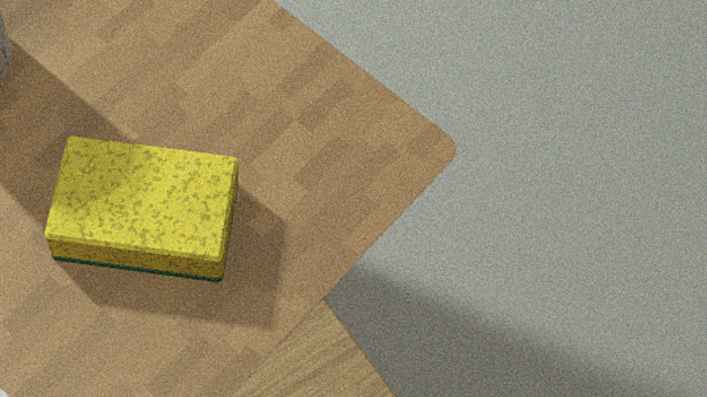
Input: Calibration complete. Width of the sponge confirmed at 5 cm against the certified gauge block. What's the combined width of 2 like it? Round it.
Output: 10 cm
